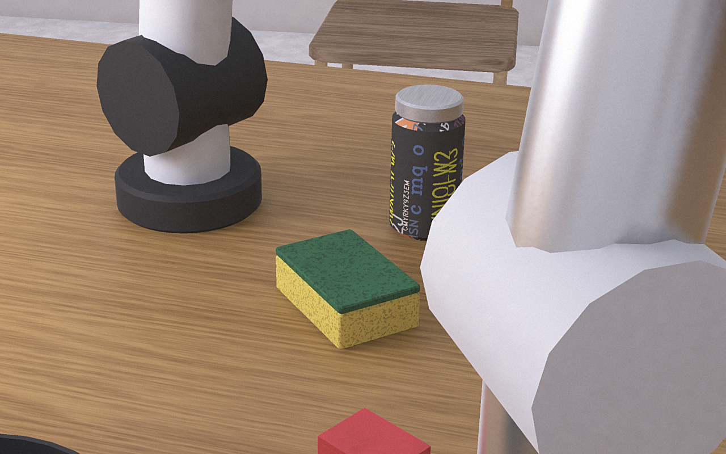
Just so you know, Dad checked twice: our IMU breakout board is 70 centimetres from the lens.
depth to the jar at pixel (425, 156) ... 93 centimetres
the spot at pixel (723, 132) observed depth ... 42.9 centimetres
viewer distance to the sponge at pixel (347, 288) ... 82.3 centimetres
